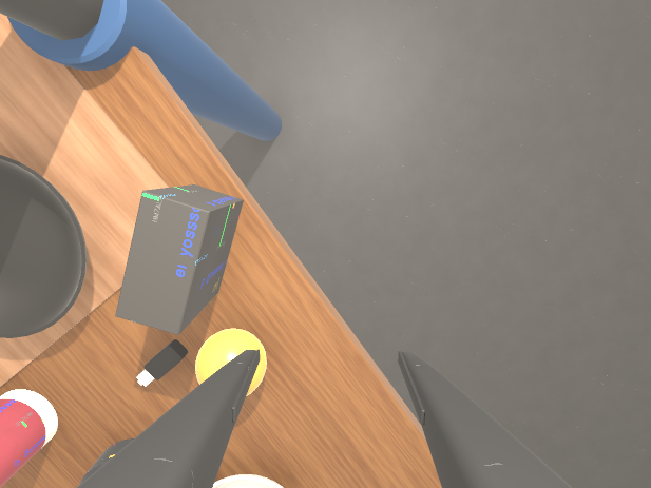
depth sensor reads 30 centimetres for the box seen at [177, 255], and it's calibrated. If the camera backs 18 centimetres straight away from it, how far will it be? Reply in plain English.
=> Going by the figure you gave, it's 48 centimetres.
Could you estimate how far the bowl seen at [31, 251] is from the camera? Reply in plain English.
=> The depth is 41 centimetres.
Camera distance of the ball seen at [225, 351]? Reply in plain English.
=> That's 37.1 centimetres.
